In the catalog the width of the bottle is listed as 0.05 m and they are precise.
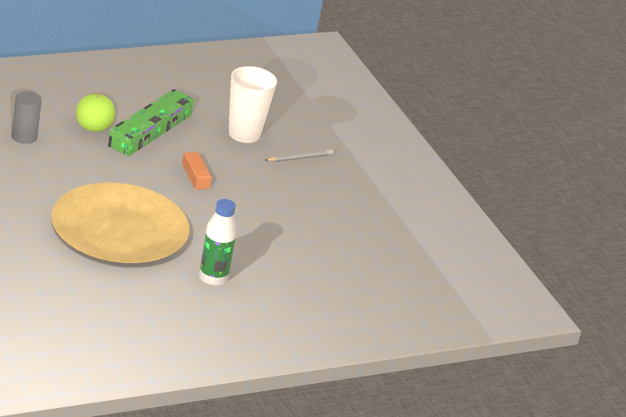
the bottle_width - 0.05 m
